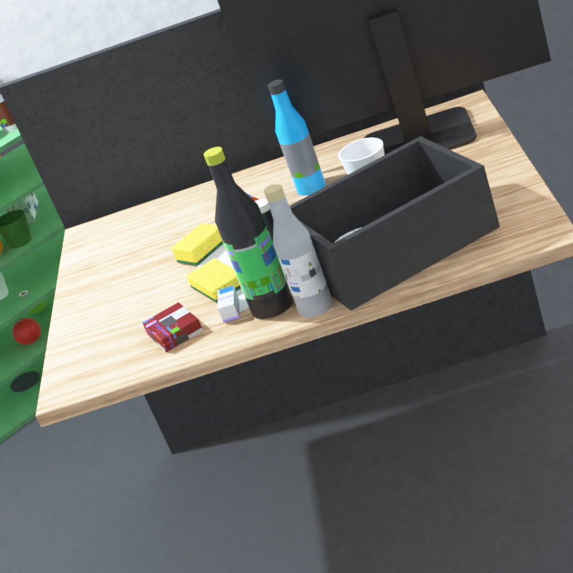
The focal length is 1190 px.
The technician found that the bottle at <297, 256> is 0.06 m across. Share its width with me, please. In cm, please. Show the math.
True size = 6.0 cm (from the question)
So the width is 6.0 cm.
